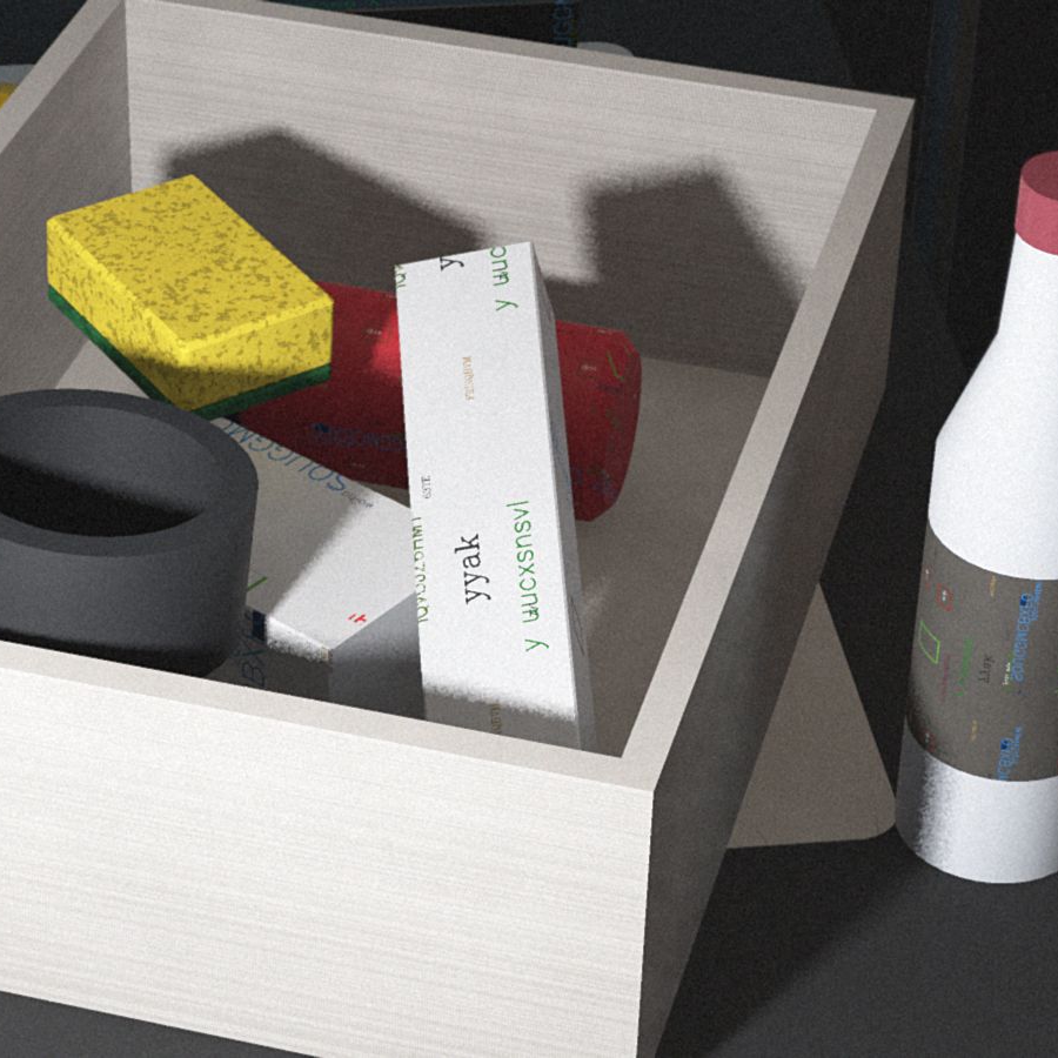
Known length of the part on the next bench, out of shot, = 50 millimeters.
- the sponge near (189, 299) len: 96 millimeters
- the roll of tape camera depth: 1110 millimeters
